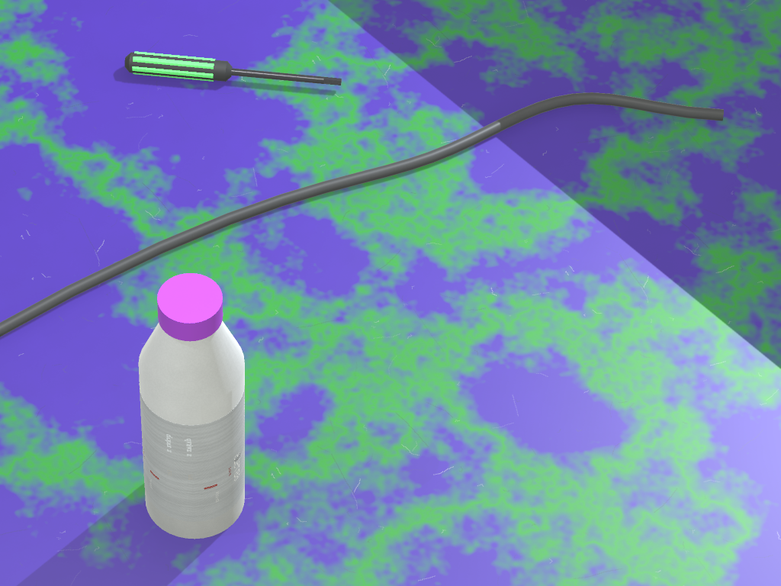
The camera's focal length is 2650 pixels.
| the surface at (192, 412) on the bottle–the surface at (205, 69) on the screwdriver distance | 0.33 m |
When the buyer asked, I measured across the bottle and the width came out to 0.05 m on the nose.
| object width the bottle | 0.05 m |
